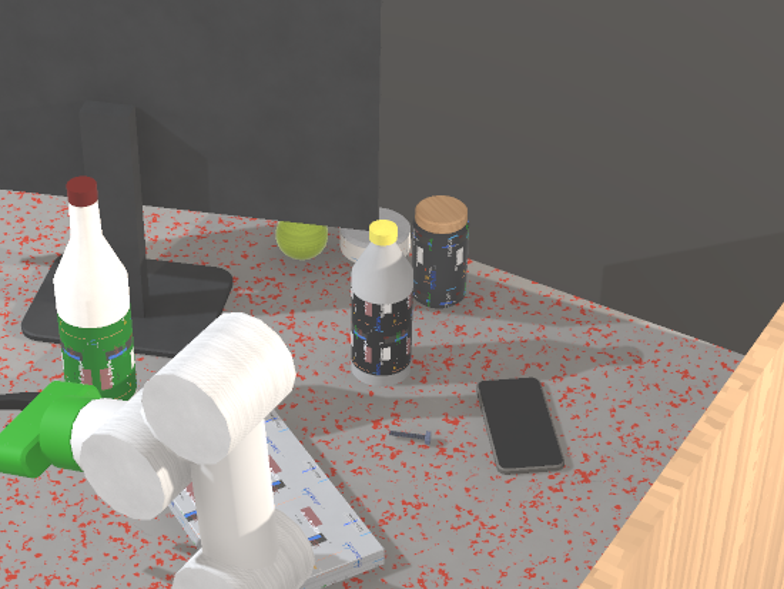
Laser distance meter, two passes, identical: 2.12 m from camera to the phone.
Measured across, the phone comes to 0.08 m.
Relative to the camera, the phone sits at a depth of 2.12 m.
